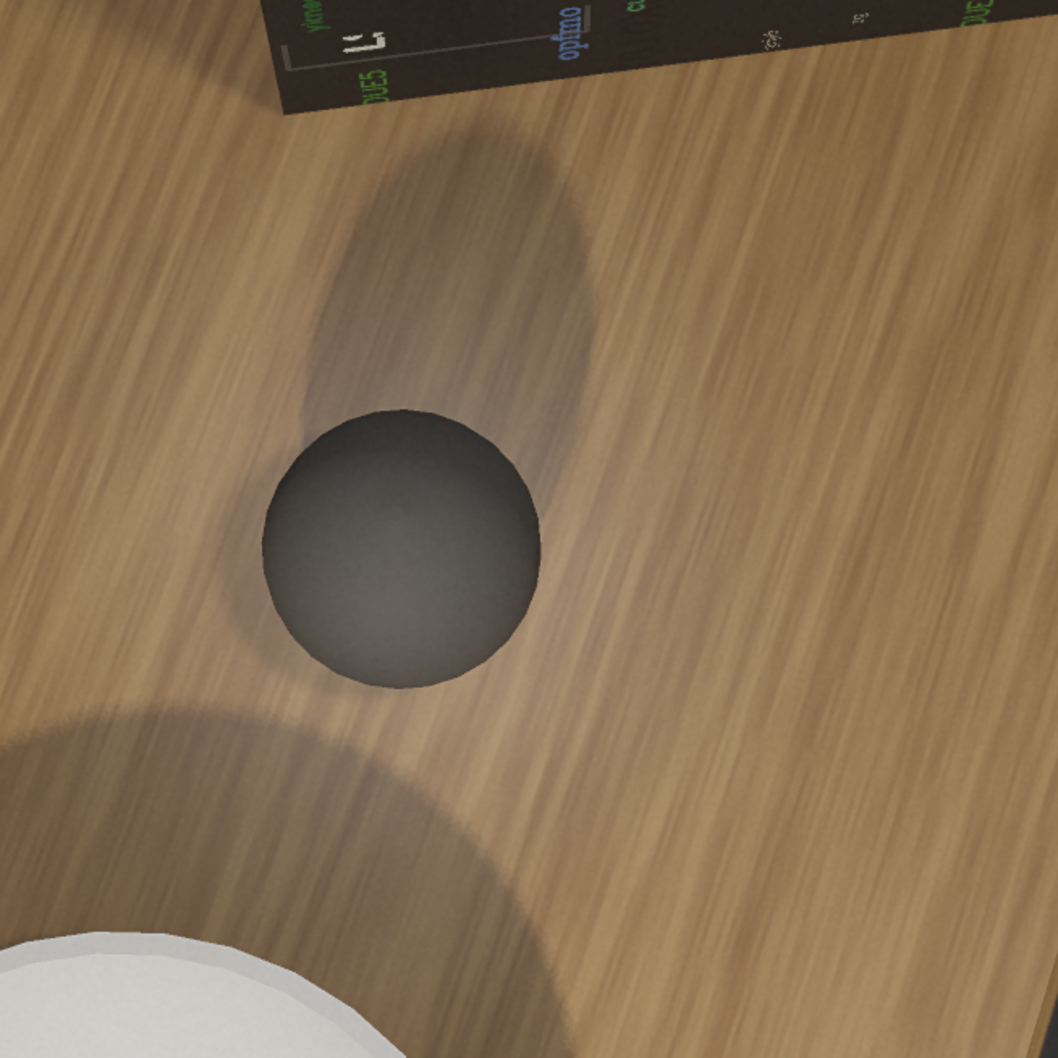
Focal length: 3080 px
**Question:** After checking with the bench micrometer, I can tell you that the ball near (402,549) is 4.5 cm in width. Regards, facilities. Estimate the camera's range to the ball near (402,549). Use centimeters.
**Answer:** 48.4 cm.

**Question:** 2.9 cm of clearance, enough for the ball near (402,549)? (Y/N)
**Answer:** N.

